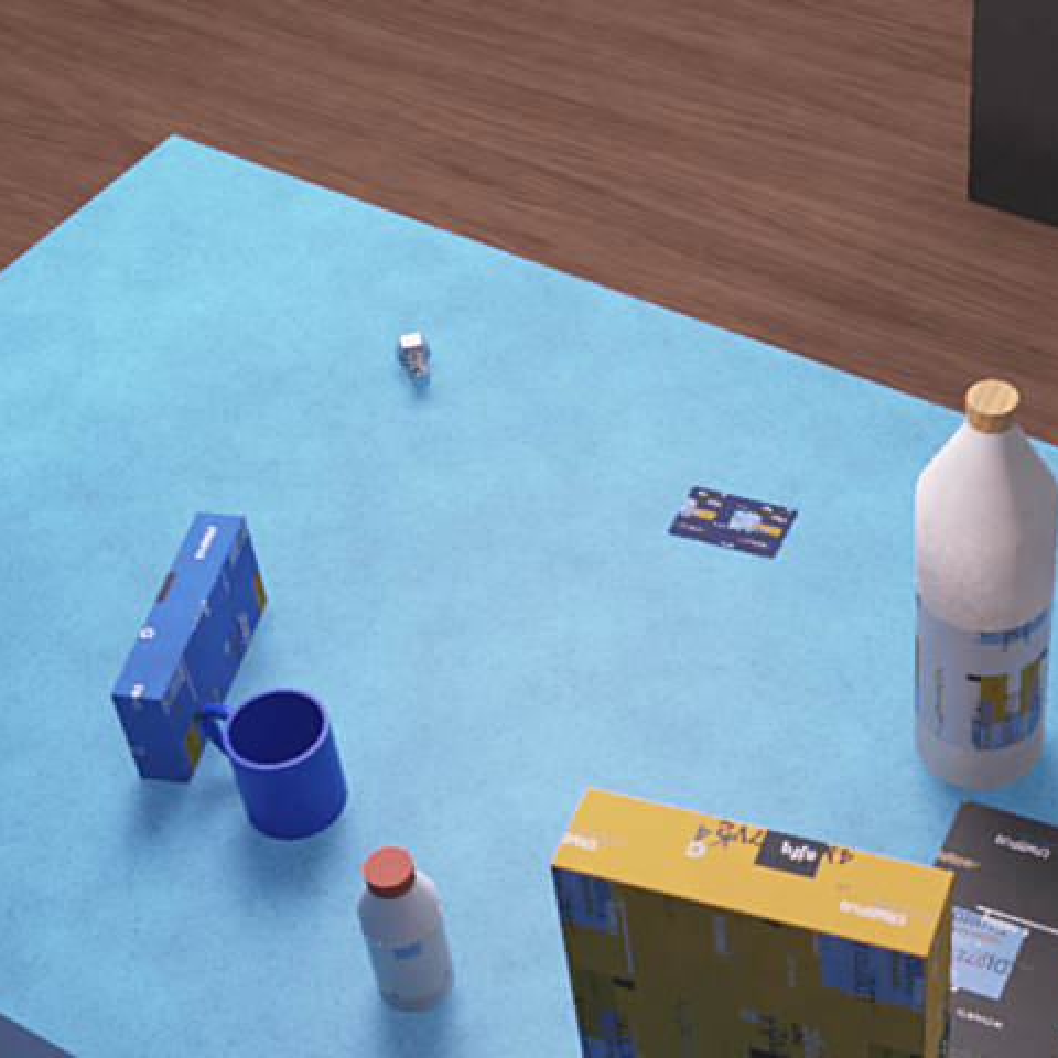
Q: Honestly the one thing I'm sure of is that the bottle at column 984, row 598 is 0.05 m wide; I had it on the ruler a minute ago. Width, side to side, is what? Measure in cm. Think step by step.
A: True size = 5.0 cm (given)
No estimate is needed, so the answer is 5.0 cm.
